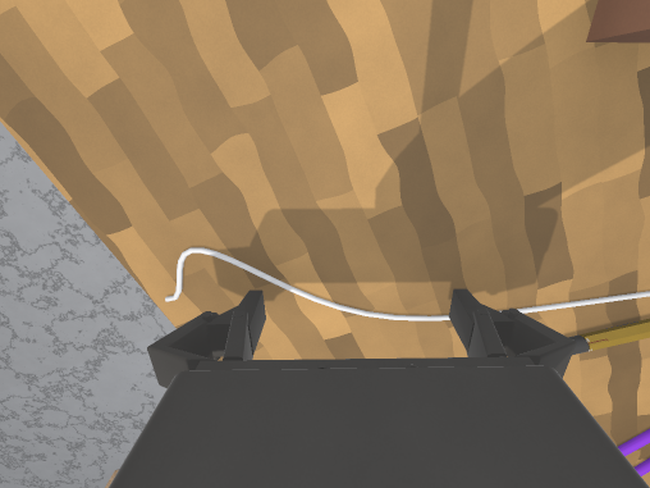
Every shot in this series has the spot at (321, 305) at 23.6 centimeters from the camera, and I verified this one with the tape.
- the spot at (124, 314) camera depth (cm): 153.1
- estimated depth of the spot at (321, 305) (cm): 23.6
